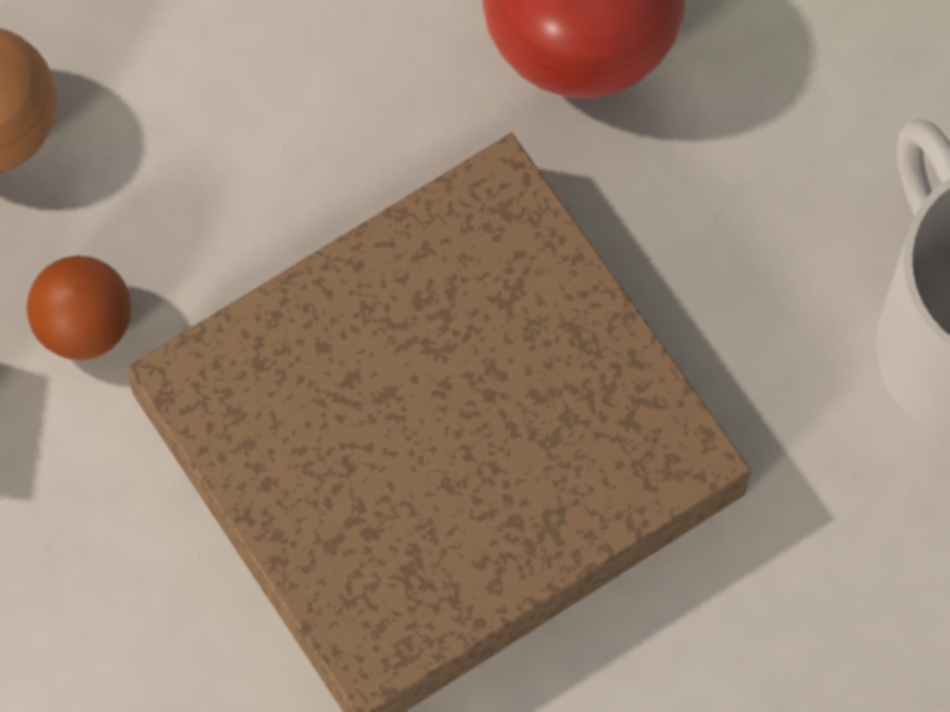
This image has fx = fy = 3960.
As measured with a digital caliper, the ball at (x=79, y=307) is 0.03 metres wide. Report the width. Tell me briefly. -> 0.03 metres, as you mentioned.
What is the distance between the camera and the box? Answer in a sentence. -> The camera is 1.13 metres from the box.
